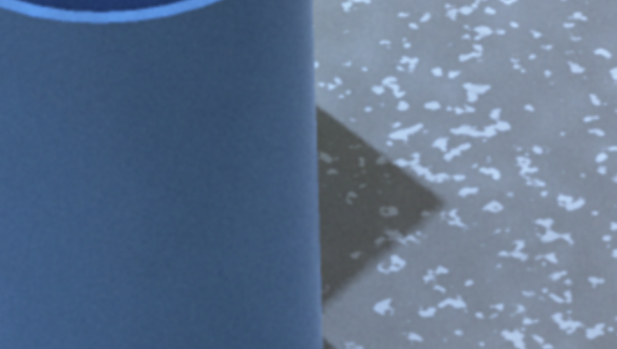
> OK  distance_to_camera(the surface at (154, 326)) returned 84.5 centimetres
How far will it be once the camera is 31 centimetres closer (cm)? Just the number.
53.5
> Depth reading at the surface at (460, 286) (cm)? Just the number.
91.8
